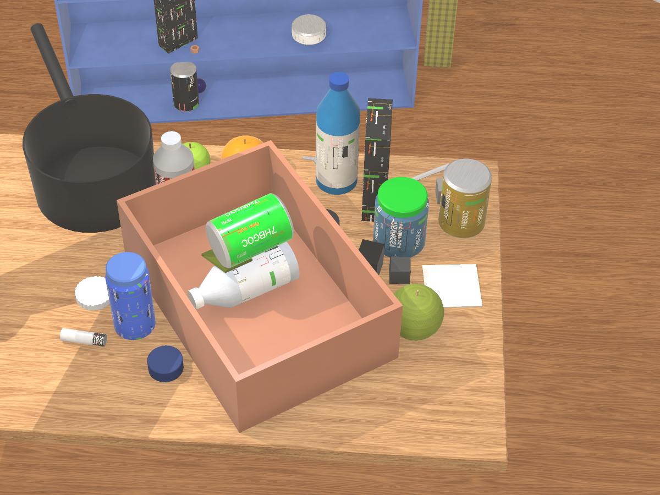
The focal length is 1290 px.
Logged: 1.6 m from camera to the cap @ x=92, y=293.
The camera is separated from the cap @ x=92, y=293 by 1.6 m.
